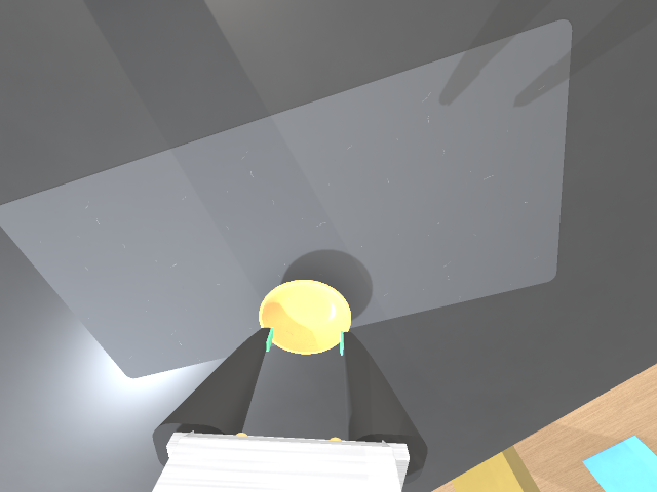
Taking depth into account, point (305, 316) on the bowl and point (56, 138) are 11.6 inches apart.
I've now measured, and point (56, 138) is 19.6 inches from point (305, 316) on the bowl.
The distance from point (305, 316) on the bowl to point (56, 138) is 19.6 inches.
